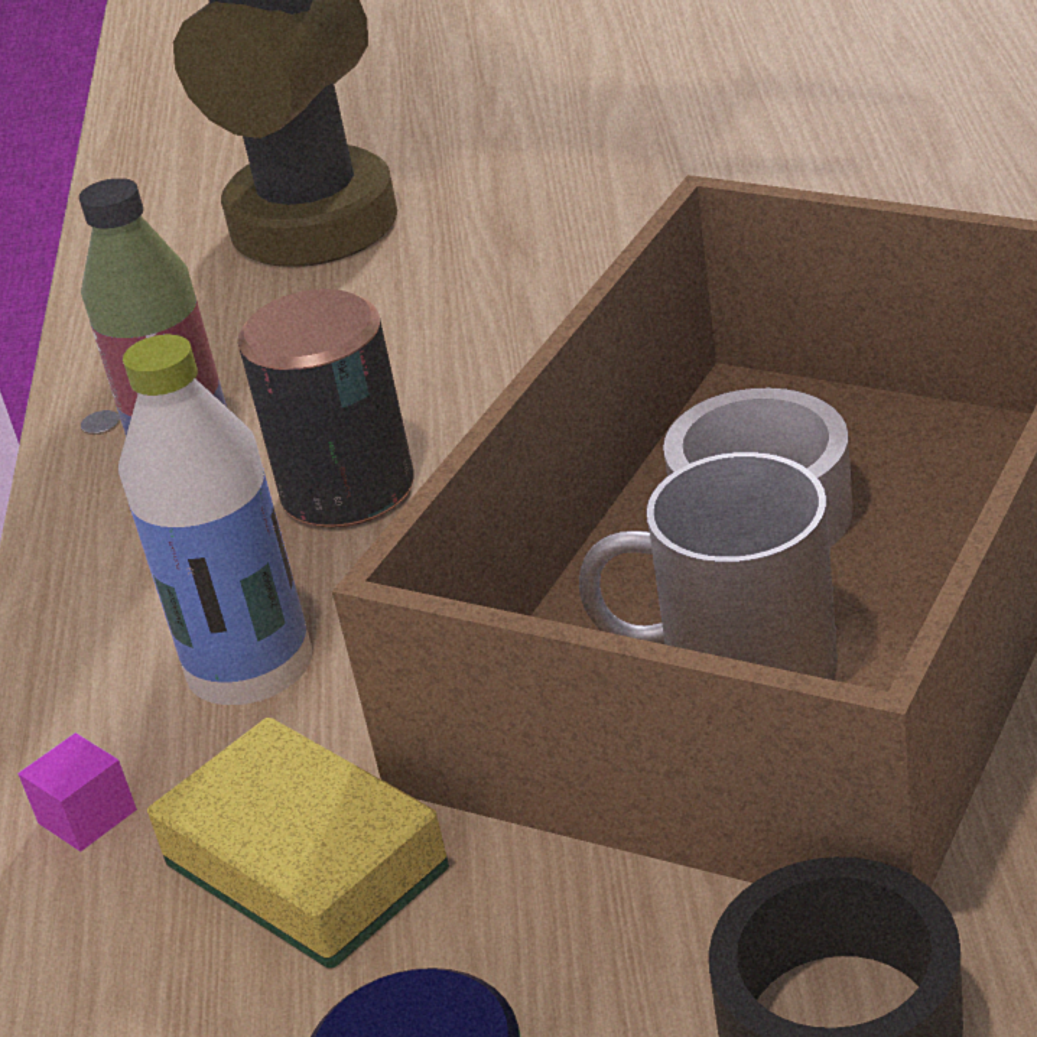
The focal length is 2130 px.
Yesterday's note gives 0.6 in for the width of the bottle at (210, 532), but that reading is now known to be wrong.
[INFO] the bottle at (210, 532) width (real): 2.4 in
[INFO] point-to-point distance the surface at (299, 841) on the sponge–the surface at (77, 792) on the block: 4.6 in
